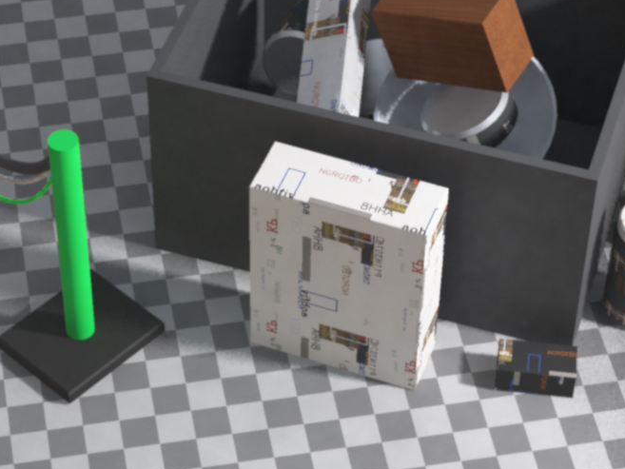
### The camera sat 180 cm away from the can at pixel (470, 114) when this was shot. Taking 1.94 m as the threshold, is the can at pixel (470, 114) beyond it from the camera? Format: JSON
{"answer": false}

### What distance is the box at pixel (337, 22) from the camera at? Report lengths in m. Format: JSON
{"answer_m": 1.79}

